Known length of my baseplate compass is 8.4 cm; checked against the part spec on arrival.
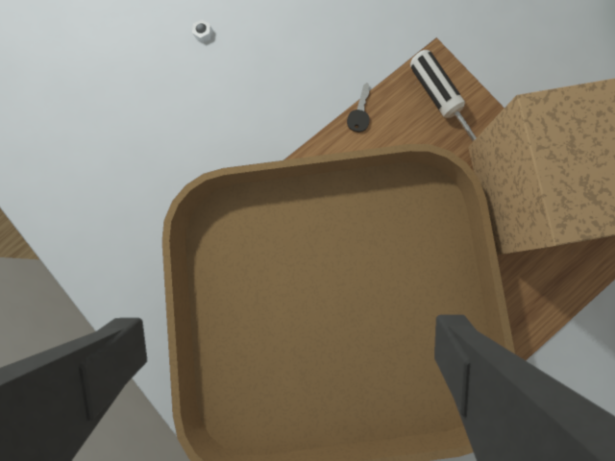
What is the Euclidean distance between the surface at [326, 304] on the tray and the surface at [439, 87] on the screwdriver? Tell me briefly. Approximately 21 cm.
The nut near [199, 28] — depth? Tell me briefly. About 35.4 cm from the camera.
